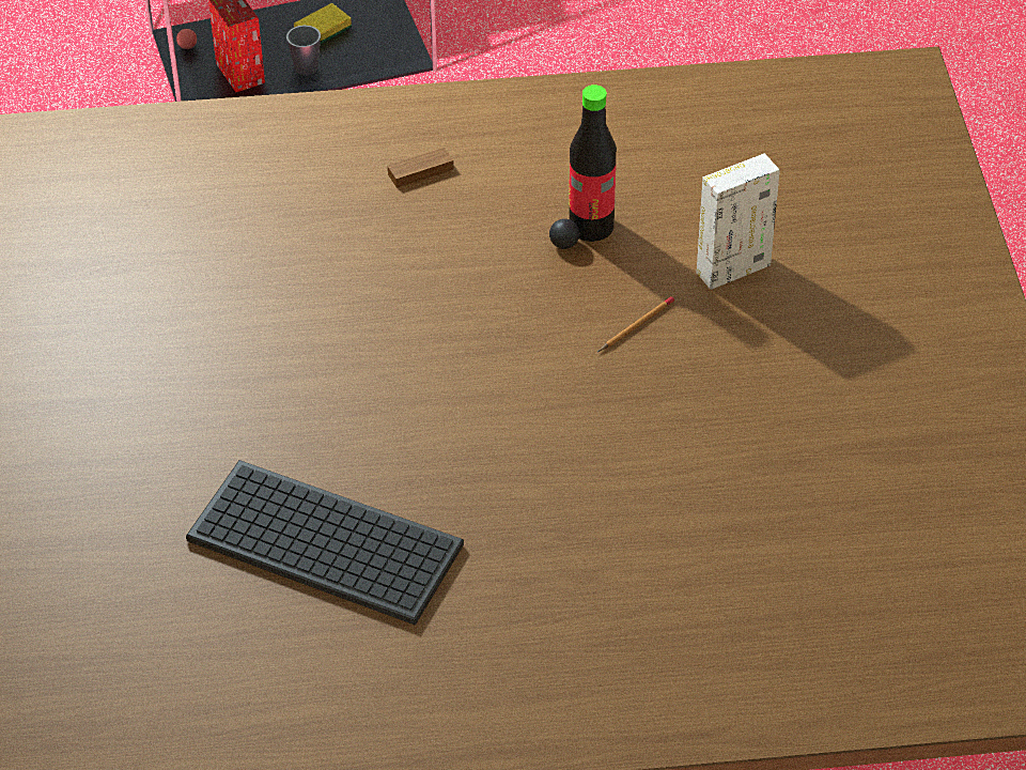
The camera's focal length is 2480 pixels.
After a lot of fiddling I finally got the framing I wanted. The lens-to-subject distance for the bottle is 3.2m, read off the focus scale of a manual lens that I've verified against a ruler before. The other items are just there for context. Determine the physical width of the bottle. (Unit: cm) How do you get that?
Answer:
Depth ≈ 320.0 cm, as given
Endpoints: (569, 162), (614, 163)
Apparent size = √((614 − 569)² + (163 − 162)²) = 45 px
True size = depth × apparent size ÷ focal length = 320.0 × 45 ÷ 2480 = 5.8 cm
